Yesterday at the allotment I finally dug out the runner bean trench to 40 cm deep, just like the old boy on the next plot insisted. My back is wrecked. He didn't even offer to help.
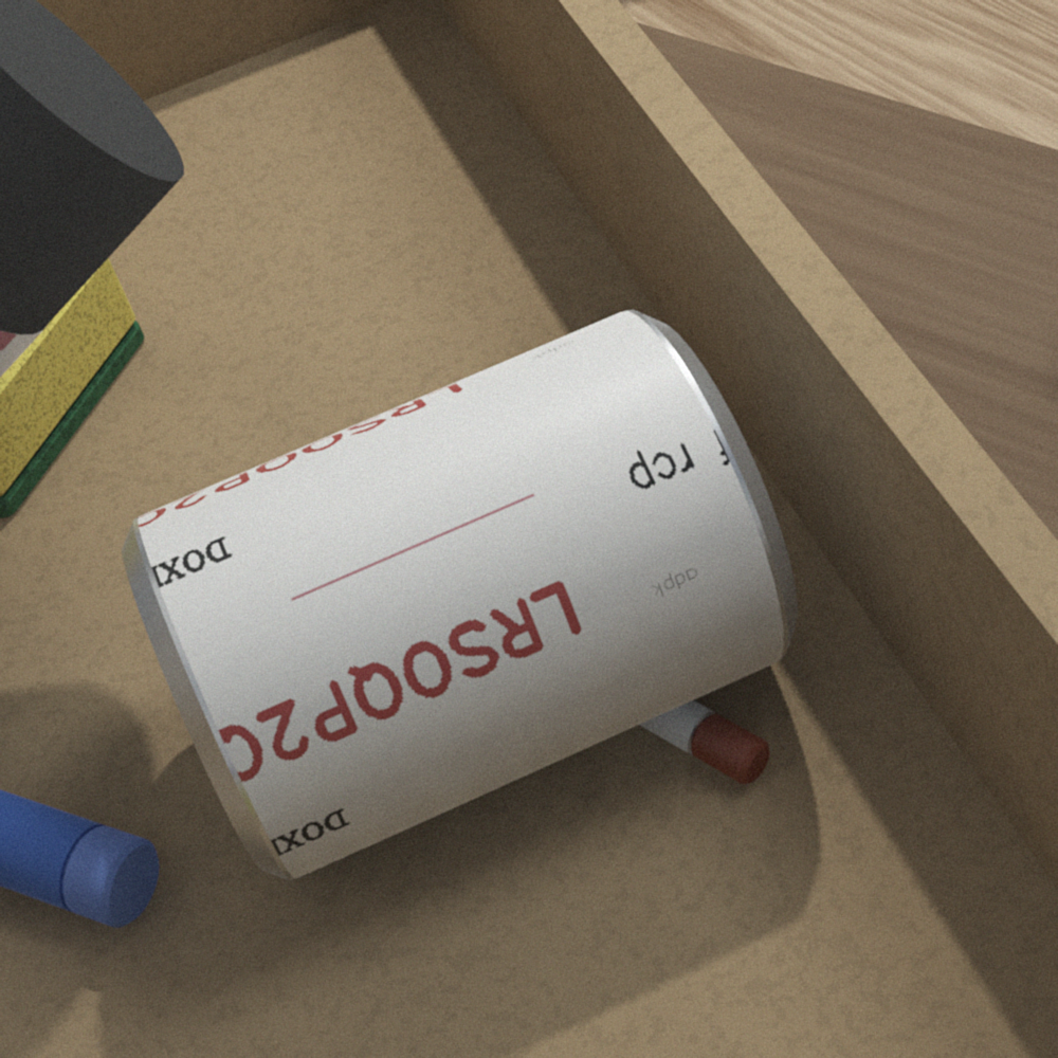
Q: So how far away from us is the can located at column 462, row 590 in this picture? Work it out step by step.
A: Actual size ≈ 10.9 cm
Edges: (181, 713), (752, 459)
Apparent size = √((752 − 181)² + (713 − 459)²) = 625 px
Focal length ≈ 1970 px
Distance from the camera = focal length × actual size / apparent size = 1970 × 10.9 / 625 = 34.4 cm
